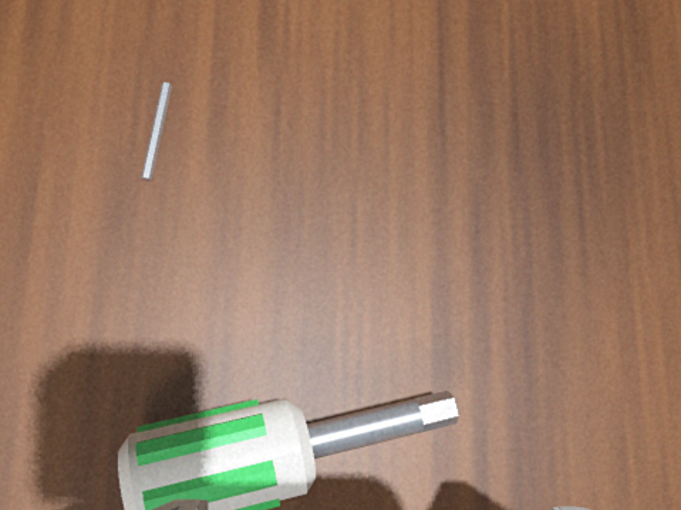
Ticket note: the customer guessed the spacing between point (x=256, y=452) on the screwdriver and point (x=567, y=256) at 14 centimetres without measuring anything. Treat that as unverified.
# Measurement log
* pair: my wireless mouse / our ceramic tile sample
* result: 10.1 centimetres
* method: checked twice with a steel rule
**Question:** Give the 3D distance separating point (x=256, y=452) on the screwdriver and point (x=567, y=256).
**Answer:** around 11.2 centimetres

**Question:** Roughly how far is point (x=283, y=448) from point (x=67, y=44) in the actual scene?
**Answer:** around 13.3 centimetres

